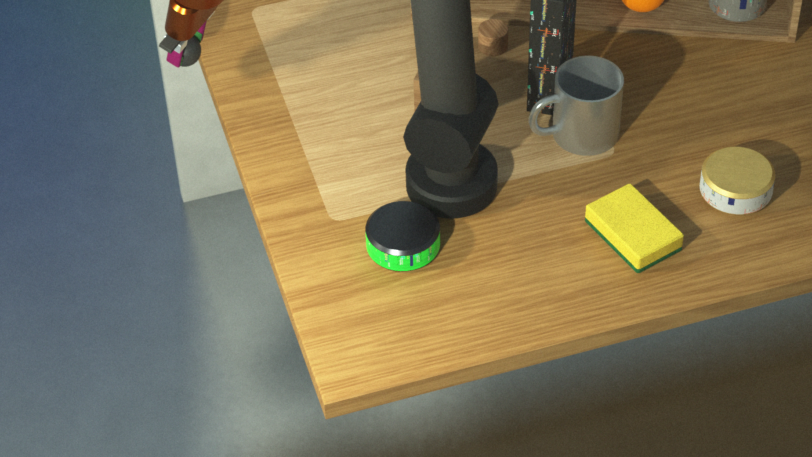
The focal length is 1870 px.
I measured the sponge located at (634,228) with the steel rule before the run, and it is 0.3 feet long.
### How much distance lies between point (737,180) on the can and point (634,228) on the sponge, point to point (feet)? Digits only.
0.4

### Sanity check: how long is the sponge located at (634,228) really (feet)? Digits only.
0.3

